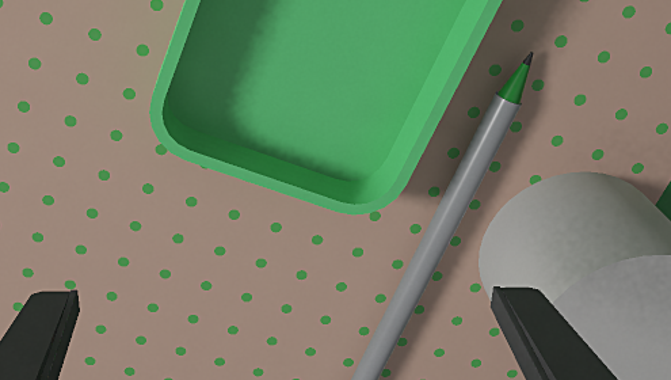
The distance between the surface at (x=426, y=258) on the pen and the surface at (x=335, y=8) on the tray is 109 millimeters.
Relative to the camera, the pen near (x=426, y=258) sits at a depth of 320 millimeters.
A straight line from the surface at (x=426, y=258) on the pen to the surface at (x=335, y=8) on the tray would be 109 millimeters long.
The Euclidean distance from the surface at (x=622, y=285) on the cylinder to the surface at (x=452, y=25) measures 106 millimeters.
